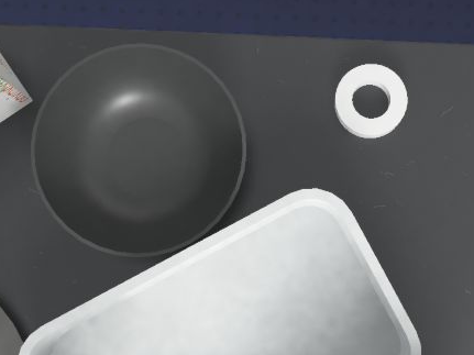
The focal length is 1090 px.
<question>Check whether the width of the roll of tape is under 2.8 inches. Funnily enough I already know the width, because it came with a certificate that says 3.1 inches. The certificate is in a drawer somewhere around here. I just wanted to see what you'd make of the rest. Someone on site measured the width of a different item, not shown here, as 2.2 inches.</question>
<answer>no</answer>
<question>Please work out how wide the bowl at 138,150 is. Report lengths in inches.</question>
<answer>about 8.5 inches</answer>
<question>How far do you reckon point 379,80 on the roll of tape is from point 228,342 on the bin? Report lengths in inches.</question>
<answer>about 12.6 inches</answer>
